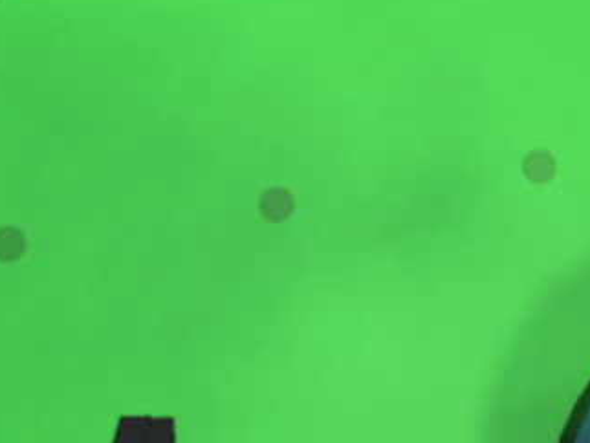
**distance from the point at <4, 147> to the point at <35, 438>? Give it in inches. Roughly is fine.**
2 inches

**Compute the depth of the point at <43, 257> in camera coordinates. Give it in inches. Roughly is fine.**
9 inches

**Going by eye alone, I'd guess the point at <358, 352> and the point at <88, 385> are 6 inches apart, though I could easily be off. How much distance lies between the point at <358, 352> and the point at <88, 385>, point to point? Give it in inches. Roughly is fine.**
2 inches

